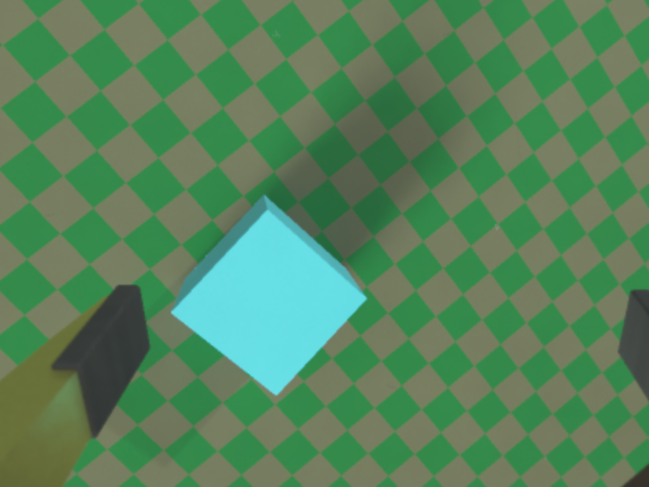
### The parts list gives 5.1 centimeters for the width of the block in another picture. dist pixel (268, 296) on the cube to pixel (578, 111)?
about 12 centimeters

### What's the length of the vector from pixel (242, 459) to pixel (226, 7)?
about 14.1 centimeters

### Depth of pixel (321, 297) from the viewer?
about 15.8 centimeters

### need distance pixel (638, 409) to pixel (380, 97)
about 15.2 centimeters

